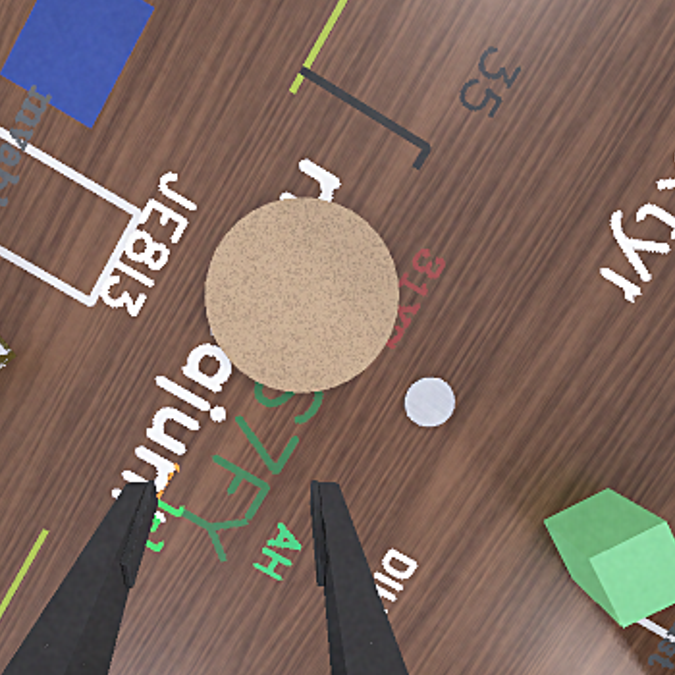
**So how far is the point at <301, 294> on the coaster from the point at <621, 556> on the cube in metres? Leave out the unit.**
0.172

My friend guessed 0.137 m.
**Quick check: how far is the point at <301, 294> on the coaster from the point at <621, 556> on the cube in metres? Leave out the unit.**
0.172

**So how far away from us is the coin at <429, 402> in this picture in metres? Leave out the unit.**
0.224

